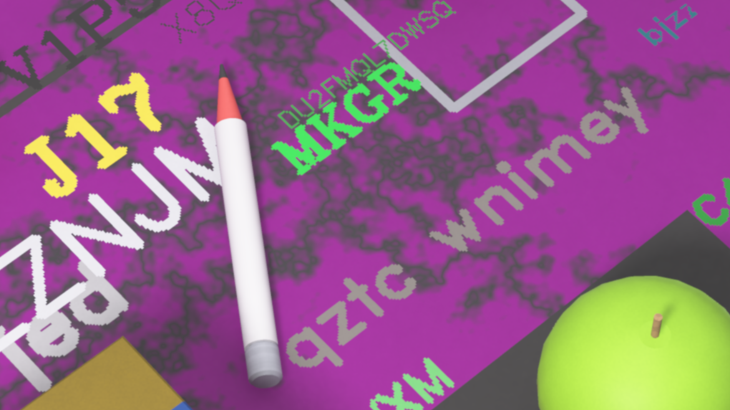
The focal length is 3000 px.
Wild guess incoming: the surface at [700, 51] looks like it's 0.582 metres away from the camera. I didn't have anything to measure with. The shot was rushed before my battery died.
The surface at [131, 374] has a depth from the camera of 0.835 metres.
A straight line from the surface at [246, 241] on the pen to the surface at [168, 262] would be 0.027 metres long.
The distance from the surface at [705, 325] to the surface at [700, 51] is 0.149 metres.
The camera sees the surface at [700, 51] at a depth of 0.994 metres.
